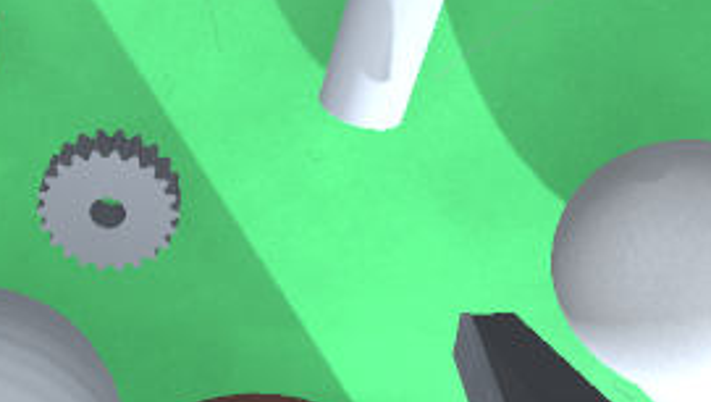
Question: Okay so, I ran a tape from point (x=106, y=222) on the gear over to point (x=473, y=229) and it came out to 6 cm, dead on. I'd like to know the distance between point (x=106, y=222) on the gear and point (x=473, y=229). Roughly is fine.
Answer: 6 cm

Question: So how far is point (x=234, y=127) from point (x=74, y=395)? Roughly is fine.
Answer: about 5 cm

